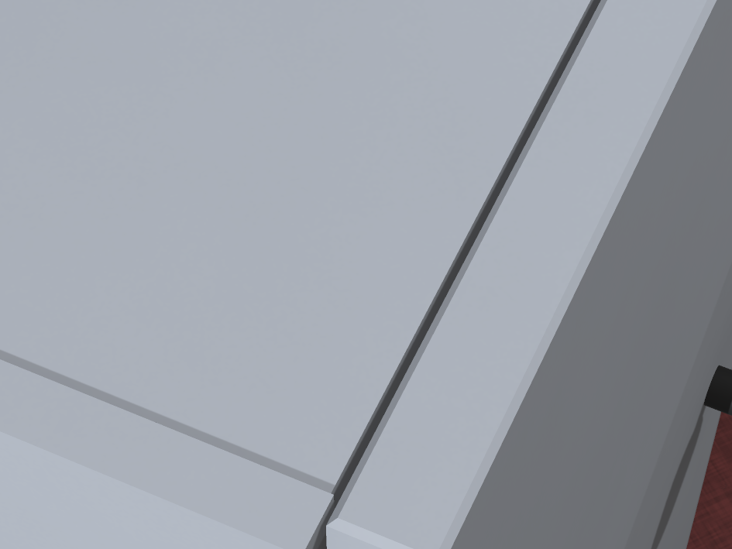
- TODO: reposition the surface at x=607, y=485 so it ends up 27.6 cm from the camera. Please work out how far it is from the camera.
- Its depth is about 38.4 cm.
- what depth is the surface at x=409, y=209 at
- It's 27.6 cm away.
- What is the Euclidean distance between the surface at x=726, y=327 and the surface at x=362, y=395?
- Straight line: 25.3 cm.
